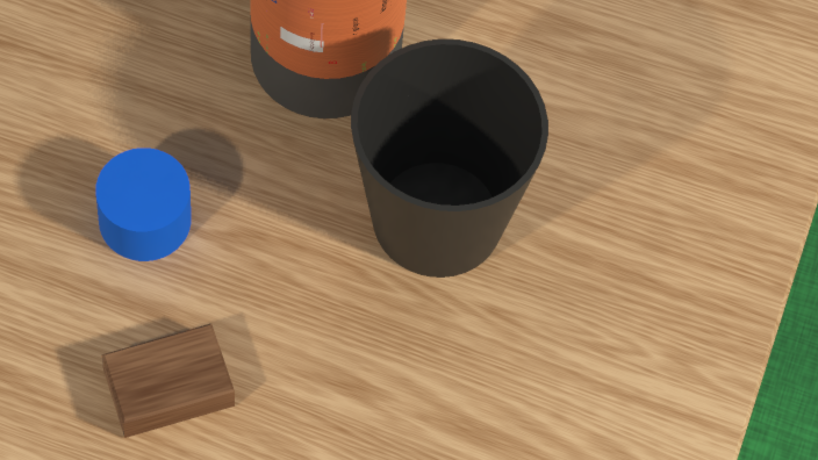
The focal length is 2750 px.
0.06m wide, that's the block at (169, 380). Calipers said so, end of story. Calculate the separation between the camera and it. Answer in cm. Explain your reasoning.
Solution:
Actual size ≈ 6.0 cm, as given
Edge pixels: (112, 396), (225, 363)
Size in pixels = √((225 - 112)² + (396 - 363)²) = 118 px
Depth = focal length · actual size / size in pixels = 2750 · 6.0 / 118 = 139.8 cm
